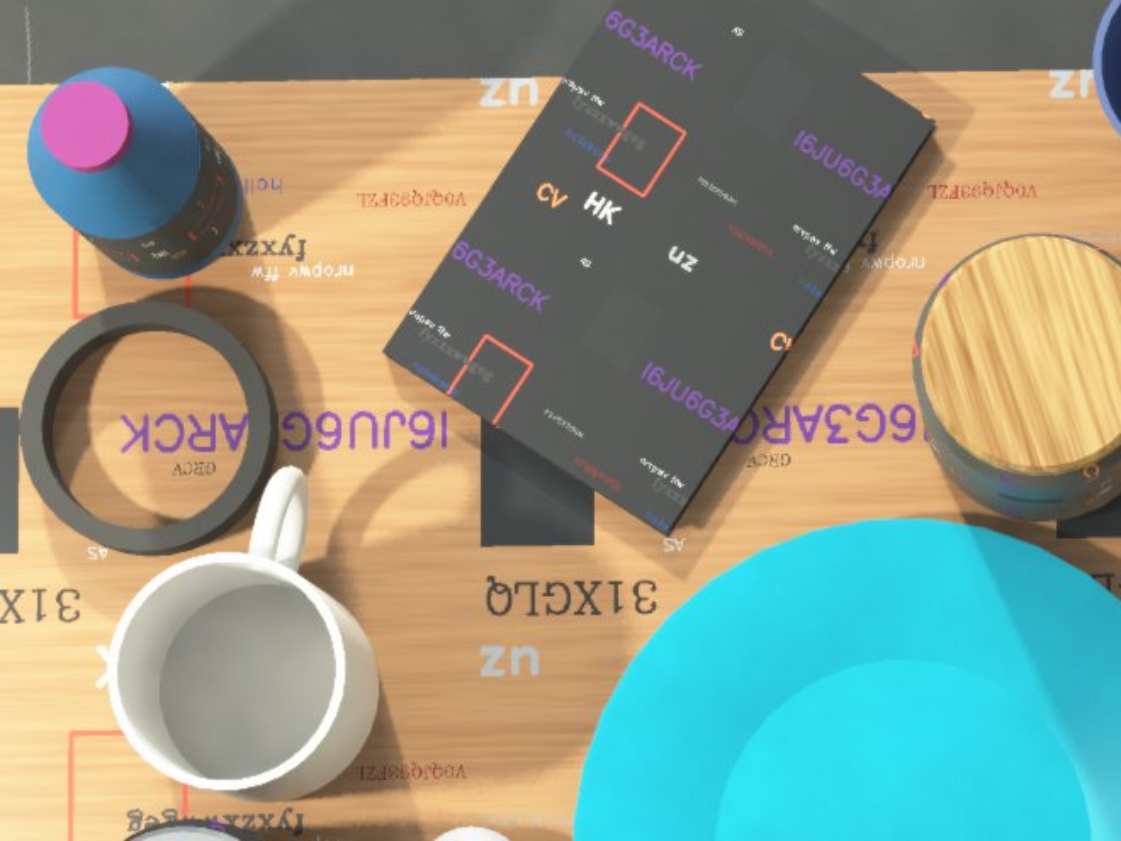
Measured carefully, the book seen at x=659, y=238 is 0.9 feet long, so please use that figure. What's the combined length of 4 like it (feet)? 3.6 feet.
